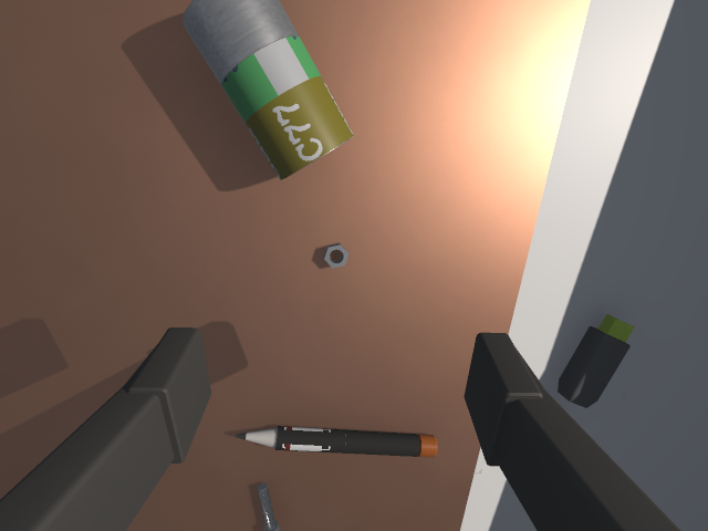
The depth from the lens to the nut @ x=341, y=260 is 182 millimetres.
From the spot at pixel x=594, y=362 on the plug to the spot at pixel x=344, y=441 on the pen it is 129 millimetres.
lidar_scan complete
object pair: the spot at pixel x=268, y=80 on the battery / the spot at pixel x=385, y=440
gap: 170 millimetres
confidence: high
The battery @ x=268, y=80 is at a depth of 137 millimetres.
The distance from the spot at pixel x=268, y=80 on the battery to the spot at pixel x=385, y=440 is 170 millimetres.
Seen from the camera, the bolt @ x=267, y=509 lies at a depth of 208 millimetres.
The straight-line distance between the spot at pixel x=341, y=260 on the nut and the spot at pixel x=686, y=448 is 242 millimetres.
